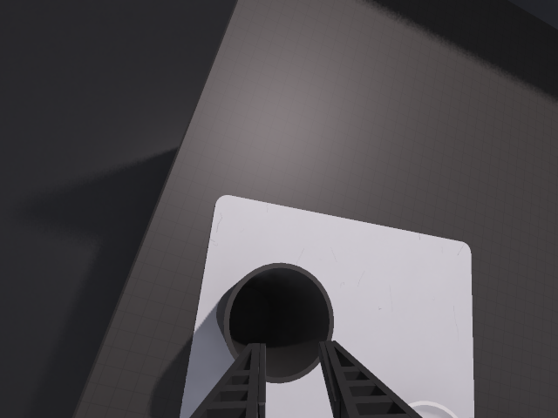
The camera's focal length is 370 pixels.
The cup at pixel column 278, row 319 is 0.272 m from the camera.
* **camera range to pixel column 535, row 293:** 0.382 m
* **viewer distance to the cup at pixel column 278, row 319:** 0.272 m
